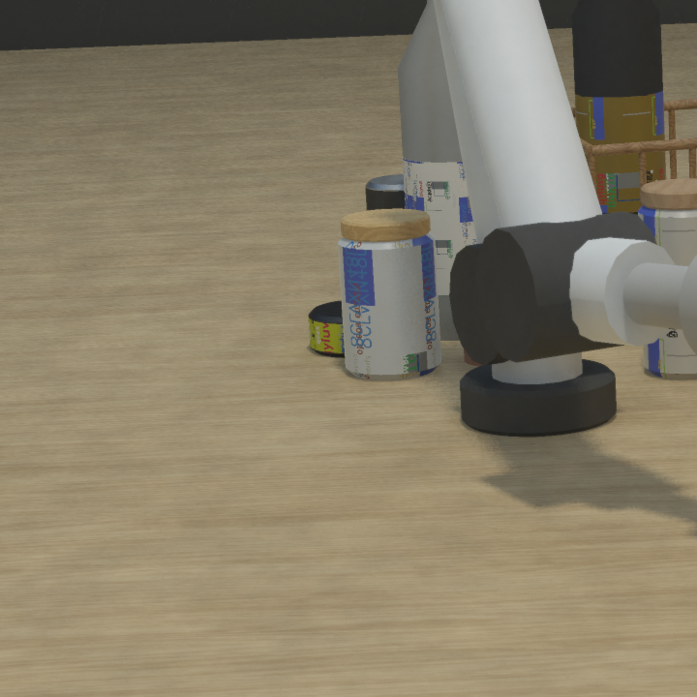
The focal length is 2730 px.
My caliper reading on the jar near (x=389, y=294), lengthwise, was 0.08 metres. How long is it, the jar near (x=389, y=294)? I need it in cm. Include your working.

True span ~ 8.0 cm (your figure)
No estimate is needed, so the answer is 8.0 cm.
